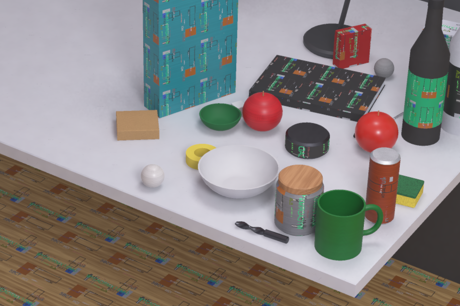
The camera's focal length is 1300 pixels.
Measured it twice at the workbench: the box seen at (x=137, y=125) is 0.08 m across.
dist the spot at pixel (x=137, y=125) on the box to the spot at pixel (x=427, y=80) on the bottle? 0.56 m.
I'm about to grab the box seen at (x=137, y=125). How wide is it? 0.08 m.
